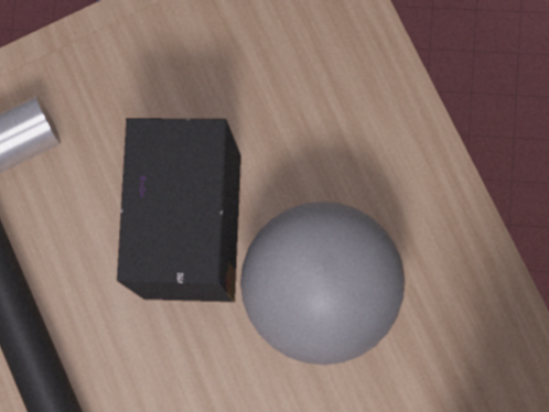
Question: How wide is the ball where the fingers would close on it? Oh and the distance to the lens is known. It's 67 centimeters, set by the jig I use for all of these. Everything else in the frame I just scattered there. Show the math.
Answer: Distance from the camera ≈ 67.0 cm (your figure)
Edges: (265, 340), (381, 225)
Span in pixels = √((381 - 265)² + (340 - 225)²) = 163 px
Focal length ≈ 1130 px
Actual span = distance from the camera × span in pixels / focal length = 67.0 × 163 / 1130 = 9.7 cm
